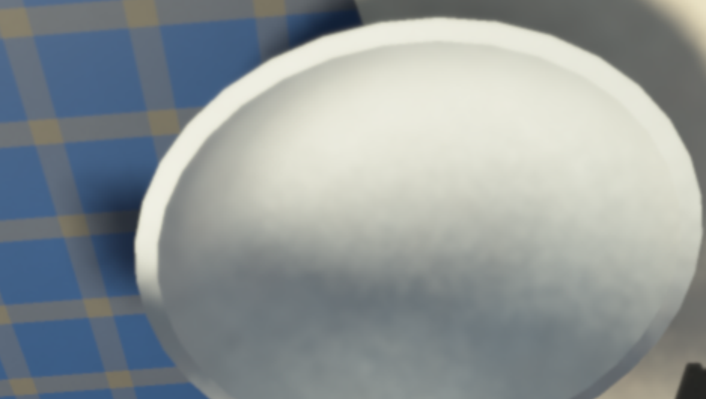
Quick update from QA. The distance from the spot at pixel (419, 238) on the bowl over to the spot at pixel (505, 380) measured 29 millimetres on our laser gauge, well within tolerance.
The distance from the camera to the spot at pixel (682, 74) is 150 millimetres.
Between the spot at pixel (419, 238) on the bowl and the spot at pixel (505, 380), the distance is 29 millimetres.
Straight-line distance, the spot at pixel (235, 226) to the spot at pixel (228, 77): 23 millimetres.
